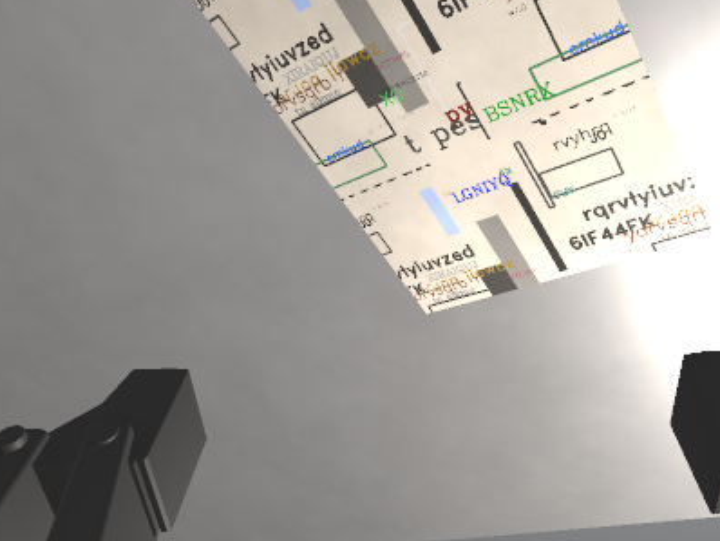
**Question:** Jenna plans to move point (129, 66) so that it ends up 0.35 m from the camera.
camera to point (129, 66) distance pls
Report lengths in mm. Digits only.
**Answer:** 427

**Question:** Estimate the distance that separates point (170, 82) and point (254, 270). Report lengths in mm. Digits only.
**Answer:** 157

